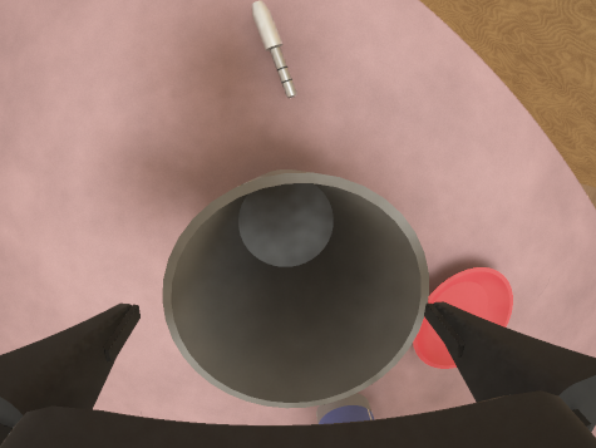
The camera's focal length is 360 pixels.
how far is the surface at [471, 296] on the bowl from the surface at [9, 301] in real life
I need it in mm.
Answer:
353
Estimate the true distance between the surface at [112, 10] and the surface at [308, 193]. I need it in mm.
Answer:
164
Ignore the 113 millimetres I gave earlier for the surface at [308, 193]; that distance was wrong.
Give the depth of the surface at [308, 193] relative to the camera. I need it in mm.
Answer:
205
